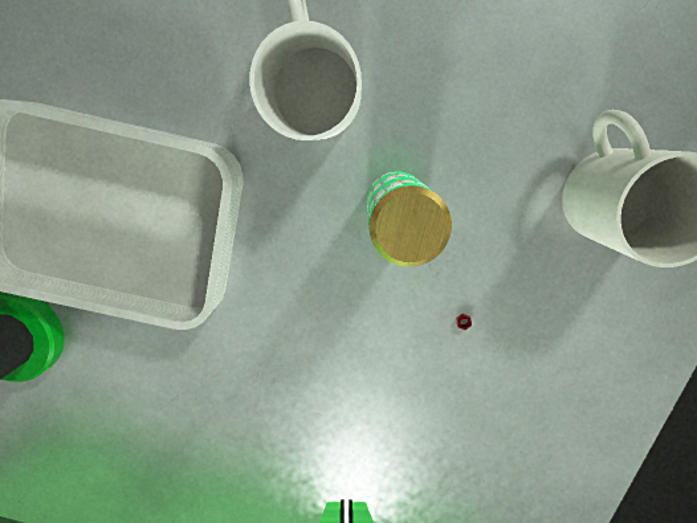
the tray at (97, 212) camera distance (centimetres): 45
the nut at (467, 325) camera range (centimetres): 47
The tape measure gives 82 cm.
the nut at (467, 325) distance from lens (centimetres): 82
